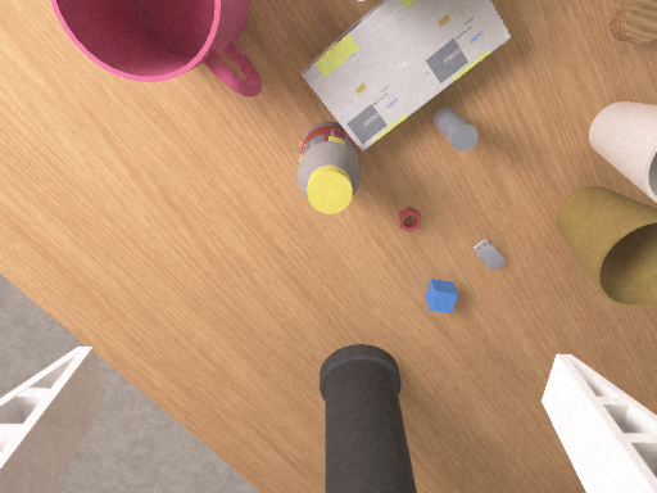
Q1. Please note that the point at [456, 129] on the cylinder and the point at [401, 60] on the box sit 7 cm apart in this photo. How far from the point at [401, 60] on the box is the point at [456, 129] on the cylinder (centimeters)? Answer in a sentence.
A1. Going straight from the point at [456, 129] on the cylinder to the point at [401, 60] on the box covers 7 cm.

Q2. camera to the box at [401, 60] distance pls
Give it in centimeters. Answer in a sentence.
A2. The camera sees the box at [401, 60] at a depth of 37 cm.

